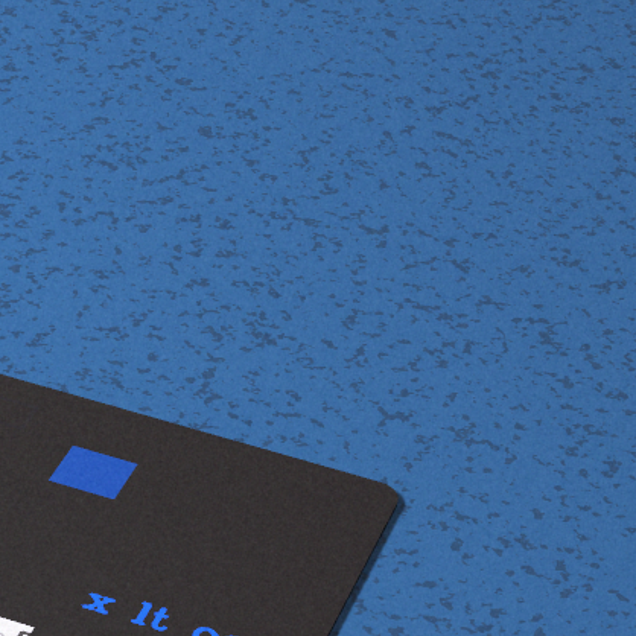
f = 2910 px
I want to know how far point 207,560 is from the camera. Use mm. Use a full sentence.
The camera is separated from point 207,560 by 357 millimetres.
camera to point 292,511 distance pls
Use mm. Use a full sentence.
The camera is separated from point 292,511 by 368 millimetres.
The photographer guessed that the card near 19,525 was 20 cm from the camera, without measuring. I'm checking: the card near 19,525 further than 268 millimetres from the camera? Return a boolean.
true
